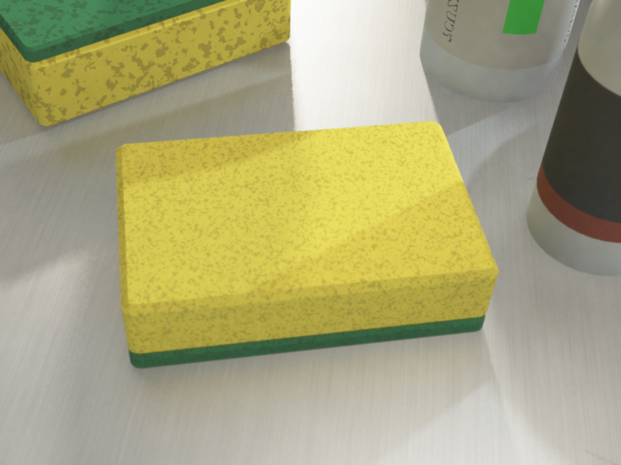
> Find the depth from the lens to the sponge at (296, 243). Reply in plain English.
The depth is 24.9 cm.
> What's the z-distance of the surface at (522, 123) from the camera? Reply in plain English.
Depth: 32.9 cm.
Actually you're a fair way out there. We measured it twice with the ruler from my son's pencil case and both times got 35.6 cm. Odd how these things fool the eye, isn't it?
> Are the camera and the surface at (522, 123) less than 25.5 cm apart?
No.
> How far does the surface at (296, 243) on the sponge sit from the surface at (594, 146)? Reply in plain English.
9.2 cm
